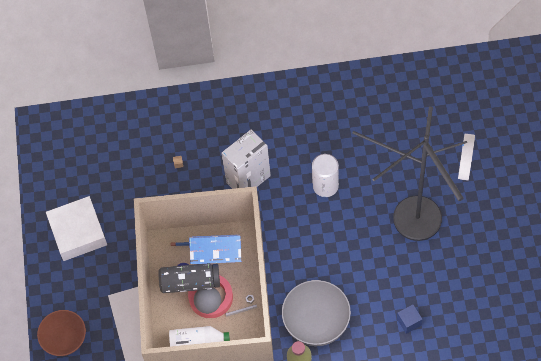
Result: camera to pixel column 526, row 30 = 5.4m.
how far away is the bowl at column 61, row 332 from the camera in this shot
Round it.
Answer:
4.3m
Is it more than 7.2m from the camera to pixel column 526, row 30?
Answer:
no
